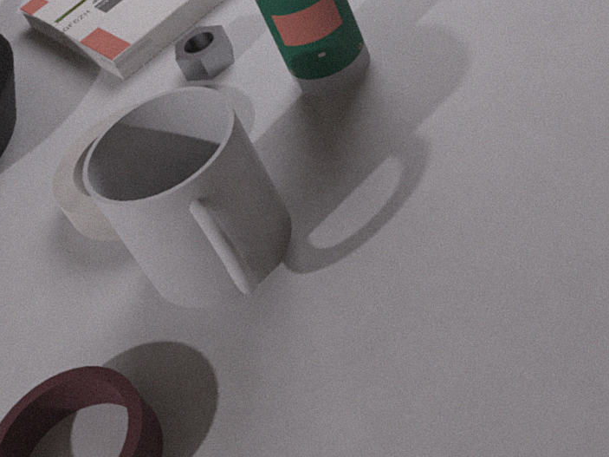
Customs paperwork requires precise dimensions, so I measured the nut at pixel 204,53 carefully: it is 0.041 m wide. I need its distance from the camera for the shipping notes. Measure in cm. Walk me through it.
True span = 4.1 cm (your figure)
Edges: (178, 66), (229, 40)
Apparent span = √((229 − 178)² + (66 − 40)²) = 57 px
Focal length ≈ 1000 px
Distance from the camera = focal length × true span ÷ apparent span = 1000 × 4.1 ÷ 57 = 71.9 cm
